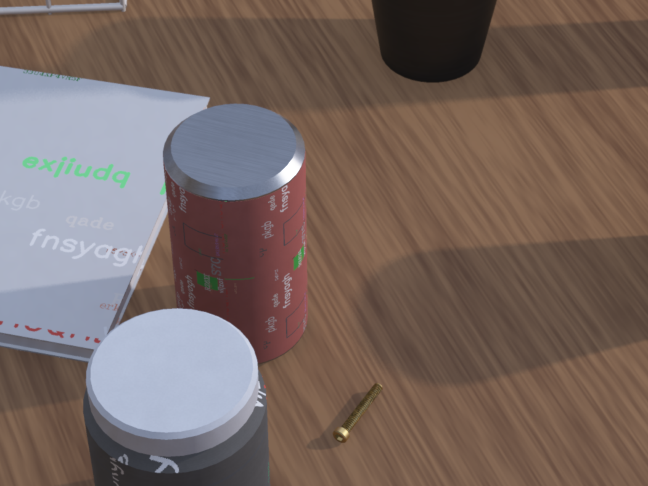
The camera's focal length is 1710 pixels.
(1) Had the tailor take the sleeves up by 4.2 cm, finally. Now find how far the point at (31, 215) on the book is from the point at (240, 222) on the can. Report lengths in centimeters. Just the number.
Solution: 18.1
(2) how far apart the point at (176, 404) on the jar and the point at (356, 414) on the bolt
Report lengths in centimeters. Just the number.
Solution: 15.4
